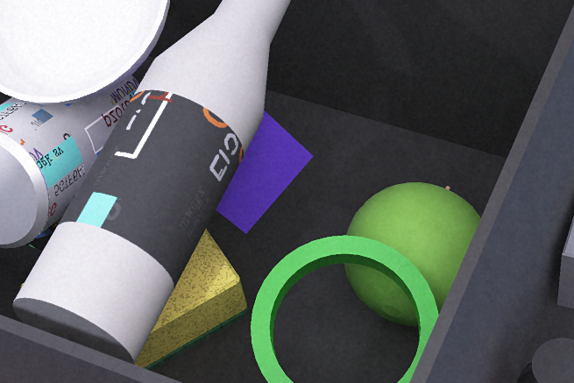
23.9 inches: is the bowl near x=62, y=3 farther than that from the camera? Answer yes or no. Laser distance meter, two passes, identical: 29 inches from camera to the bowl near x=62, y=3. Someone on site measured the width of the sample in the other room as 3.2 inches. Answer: Yes
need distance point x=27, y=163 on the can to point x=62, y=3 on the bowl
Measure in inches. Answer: 4.4 inches
